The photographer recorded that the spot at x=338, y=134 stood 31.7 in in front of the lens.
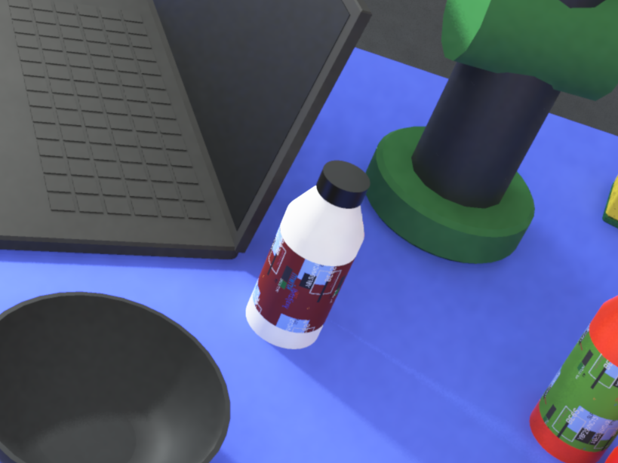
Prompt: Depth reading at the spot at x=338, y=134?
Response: The spot at x=338, y=134 sits 31.7 in from the camera.

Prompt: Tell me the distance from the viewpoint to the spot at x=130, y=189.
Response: Measured from the camera, the spot at x=130, y=189 is 26.4 in away.

